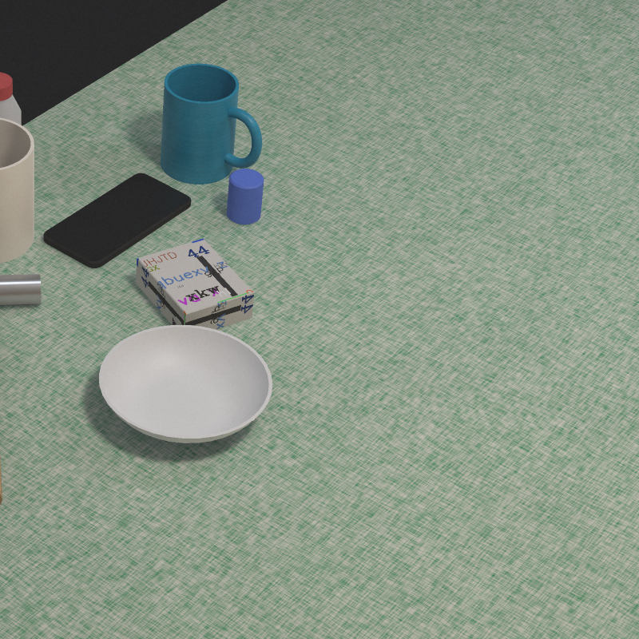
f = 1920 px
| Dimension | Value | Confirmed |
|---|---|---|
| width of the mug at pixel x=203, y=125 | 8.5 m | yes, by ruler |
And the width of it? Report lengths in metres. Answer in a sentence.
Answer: Roughly 0.09 m. The 8.5 m figure must have the wrong number or unit.
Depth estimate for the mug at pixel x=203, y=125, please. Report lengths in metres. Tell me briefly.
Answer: About 1.8 m.
